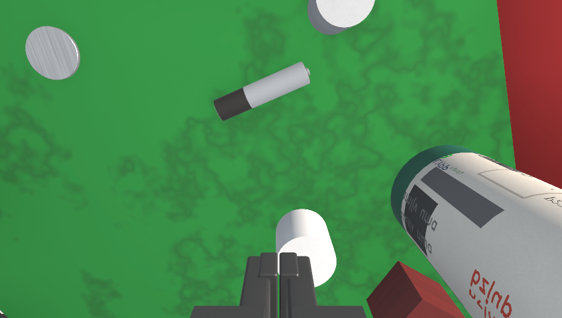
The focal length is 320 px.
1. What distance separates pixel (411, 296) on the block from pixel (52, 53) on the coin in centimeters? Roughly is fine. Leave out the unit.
20
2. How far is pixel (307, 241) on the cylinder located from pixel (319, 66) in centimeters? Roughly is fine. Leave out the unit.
8
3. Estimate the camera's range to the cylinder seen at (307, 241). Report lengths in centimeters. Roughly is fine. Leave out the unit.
14
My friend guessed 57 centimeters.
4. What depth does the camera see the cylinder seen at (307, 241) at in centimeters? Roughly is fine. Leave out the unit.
14
